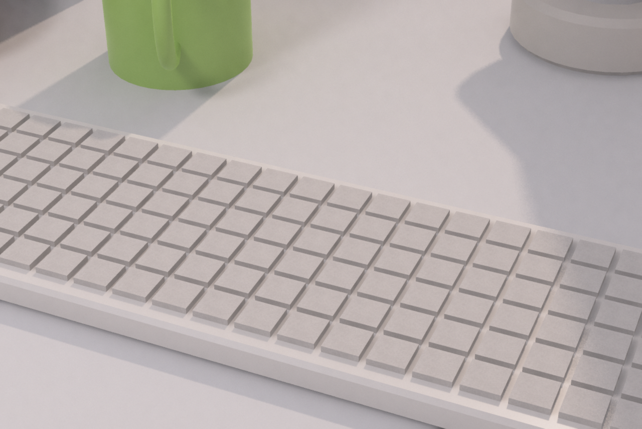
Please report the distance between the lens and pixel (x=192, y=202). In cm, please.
roughly 57.8 cm
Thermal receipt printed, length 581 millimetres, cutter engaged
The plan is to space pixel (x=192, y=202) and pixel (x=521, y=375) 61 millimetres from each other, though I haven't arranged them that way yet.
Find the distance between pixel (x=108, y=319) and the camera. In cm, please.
roughly 51.6 cm
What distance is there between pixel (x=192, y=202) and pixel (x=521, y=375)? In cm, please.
roughly 18.5 cm
